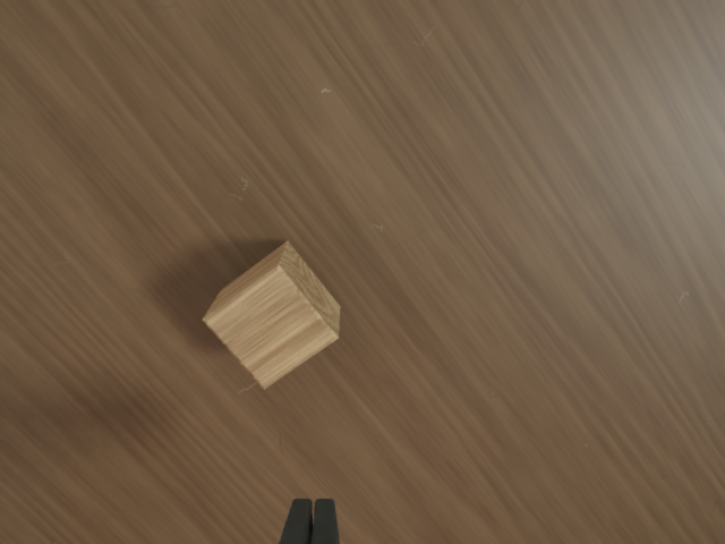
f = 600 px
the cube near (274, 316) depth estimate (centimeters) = 16.1
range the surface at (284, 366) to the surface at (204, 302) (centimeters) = 4
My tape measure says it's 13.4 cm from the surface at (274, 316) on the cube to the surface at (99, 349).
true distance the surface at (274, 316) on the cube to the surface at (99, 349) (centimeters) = 13.4
